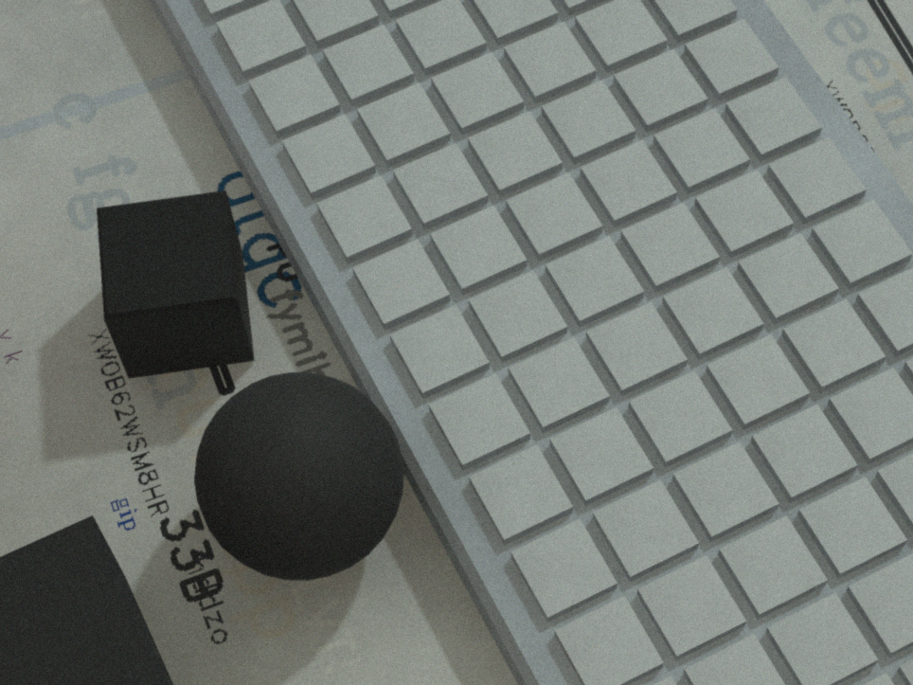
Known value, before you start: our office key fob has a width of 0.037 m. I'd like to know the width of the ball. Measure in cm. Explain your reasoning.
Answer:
Distance ≈ 37.0 cm
Endpoints: (225, 403), (372, 549)
Apparent size = sqrt((372 - 225)^2 + (549 - 403)^2) = 207 px
Focal length ≈ 1840 px
Real size = distance * apparent size / focal length = 37.0 * 207 / 1840 = 4.2 cm
